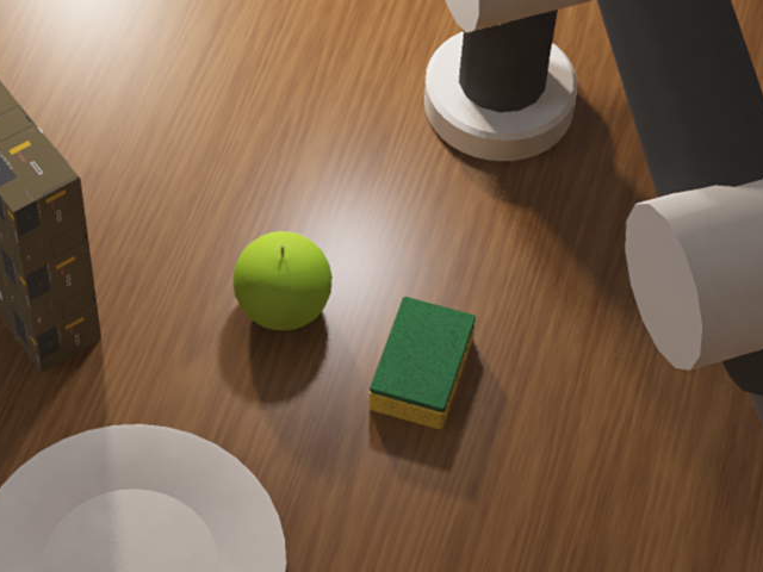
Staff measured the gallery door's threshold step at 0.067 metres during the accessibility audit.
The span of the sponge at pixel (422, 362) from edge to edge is 0.06 metres.
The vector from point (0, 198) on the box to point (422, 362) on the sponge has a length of 0.35 metres.
